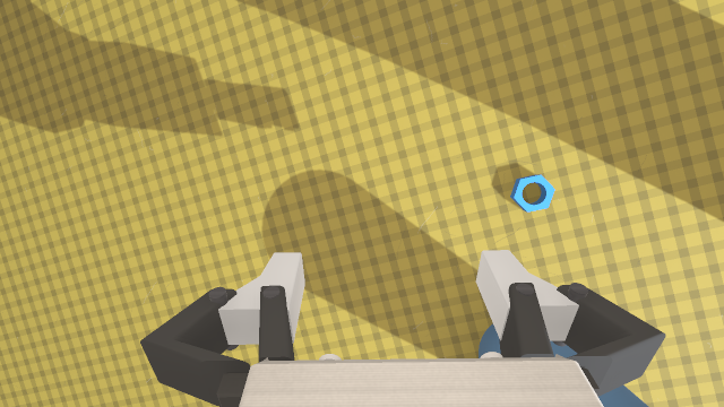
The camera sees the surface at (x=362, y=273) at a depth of 0.238 m.
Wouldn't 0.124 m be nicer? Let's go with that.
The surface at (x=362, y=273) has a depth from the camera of 0.238 m.
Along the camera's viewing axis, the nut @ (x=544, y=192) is 0.206 m out.
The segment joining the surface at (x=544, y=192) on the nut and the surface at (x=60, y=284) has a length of 0.358 m.
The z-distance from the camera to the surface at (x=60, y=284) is 0.285 m.
